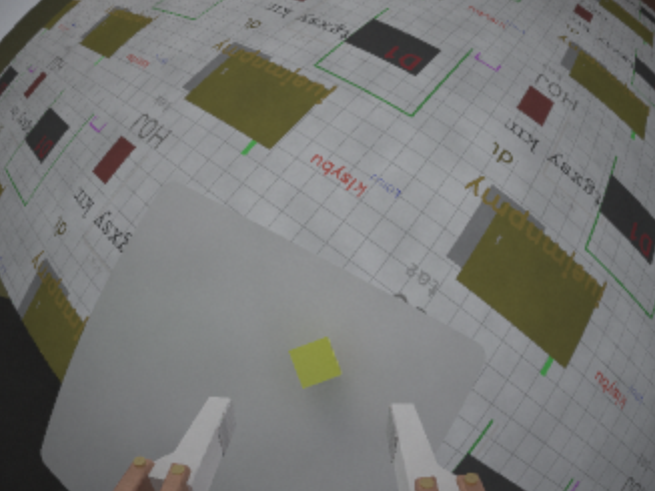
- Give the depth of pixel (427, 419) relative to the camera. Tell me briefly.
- 0.21 meters.
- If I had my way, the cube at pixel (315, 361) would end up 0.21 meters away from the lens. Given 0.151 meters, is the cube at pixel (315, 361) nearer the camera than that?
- No
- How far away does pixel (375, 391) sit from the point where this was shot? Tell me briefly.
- Approximately 0.218 meters.
